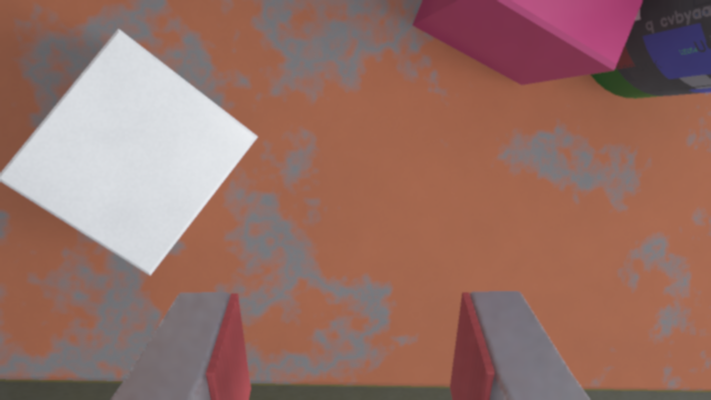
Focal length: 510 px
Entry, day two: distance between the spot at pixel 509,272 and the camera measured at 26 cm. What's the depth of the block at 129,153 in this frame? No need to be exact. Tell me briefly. 16 cm.
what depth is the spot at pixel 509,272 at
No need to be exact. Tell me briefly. 26 cm.
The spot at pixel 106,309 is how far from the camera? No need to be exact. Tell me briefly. 21 cm from the camera.
